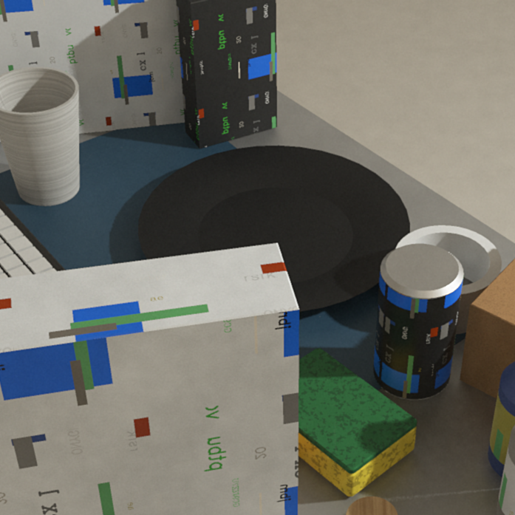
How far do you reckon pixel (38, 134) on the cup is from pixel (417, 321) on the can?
approximately 420 millimeters

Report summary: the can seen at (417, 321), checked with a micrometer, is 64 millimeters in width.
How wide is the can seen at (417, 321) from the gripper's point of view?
64 millimeters

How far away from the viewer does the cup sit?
approximately 1064 millimeters

